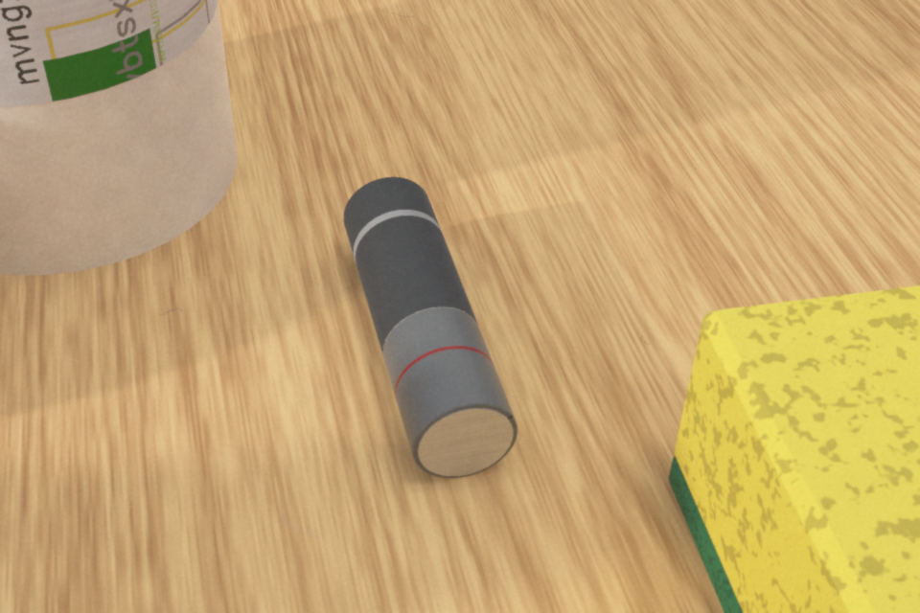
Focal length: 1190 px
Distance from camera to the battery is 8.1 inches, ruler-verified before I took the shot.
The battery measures 0.7 inches across.
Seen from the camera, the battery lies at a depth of 8.1 inches.
